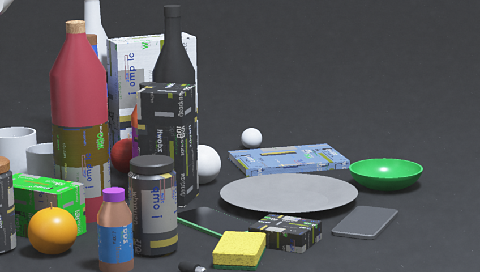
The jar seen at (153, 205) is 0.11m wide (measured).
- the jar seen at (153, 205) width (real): 0.11m
